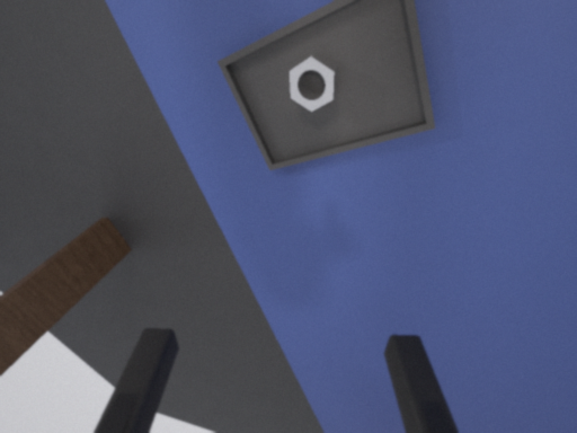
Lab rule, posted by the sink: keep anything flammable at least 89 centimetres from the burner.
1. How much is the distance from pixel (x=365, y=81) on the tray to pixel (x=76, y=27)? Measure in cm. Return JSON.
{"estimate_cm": 133.9}
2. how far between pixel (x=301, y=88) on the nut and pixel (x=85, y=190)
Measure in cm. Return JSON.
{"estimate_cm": 186.9}
